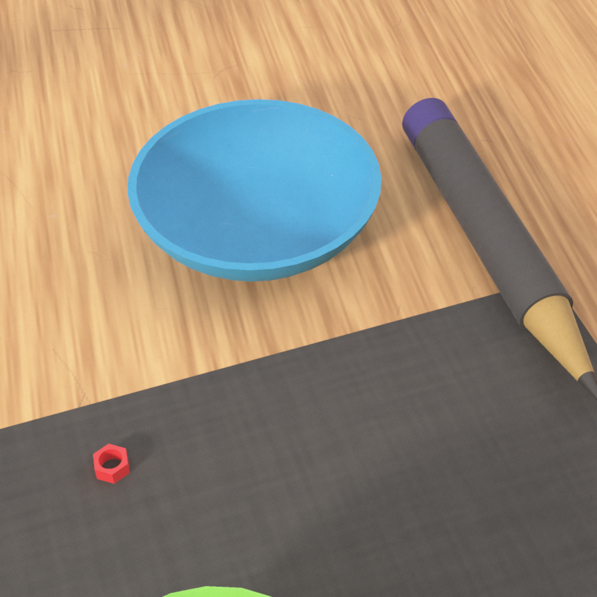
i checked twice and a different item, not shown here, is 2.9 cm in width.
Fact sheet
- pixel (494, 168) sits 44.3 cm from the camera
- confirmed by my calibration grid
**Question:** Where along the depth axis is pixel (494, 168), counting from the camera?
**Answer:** The range from the camera to pixel (494, 168) is 44.3 cm.

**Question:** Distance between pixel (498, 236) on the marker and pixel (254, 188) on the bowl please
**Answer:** As the crow flies, pixel (498, 236) on the marker to pixel (254, 188) on the bowl is 9.9 cm.

